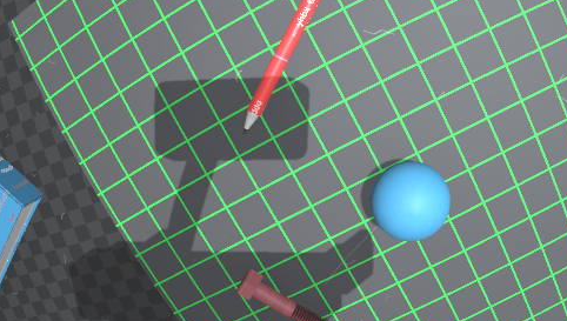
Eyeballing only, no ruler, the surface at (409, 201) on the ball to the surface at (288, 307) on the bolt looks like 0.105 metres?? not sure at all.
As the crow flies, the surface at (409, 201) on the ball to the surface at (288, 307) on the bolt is 0.096 metres.
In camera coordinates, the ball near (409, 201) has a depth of 0.229 metres.
